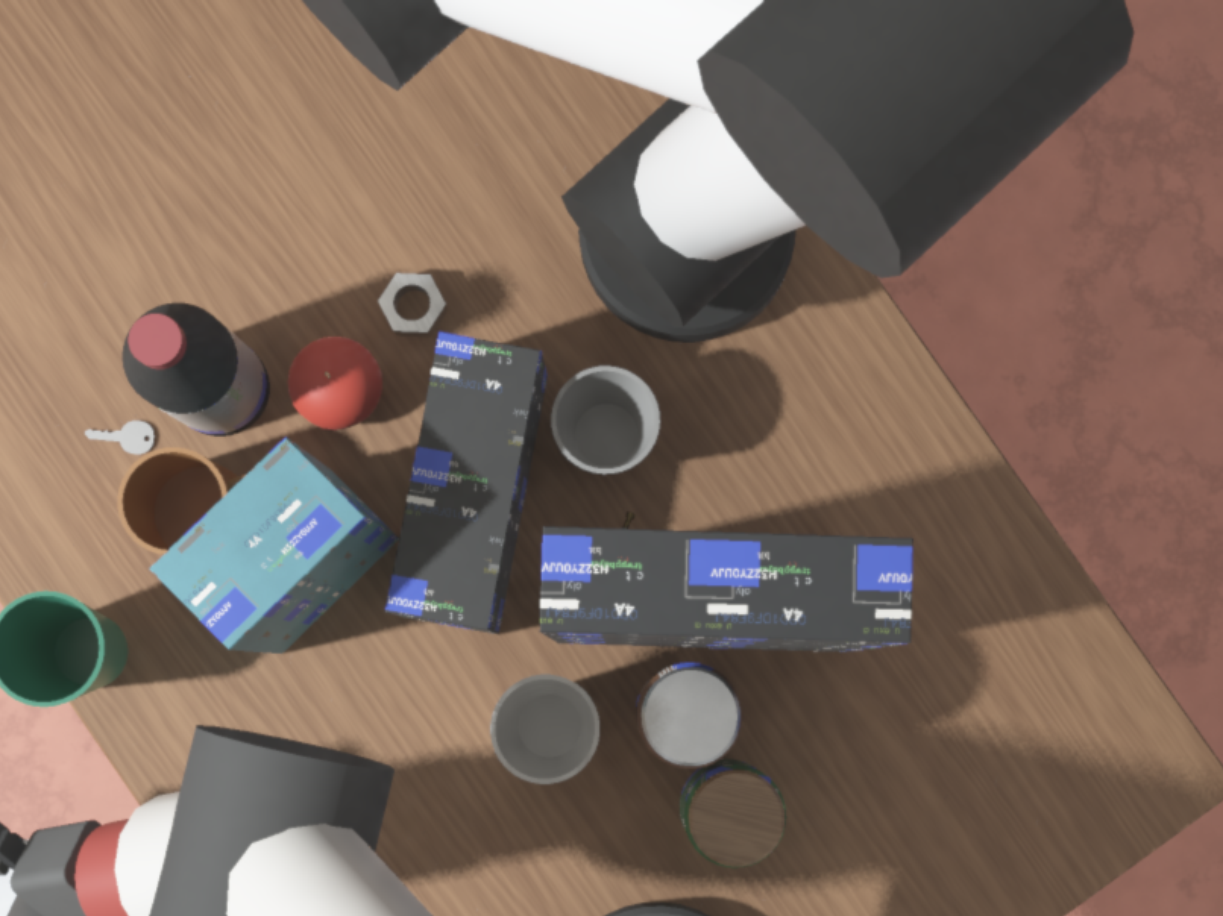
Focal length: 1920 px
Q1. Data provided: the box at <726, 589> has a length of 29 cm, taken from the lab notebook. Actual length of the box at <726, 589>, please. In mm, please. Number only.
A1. 290

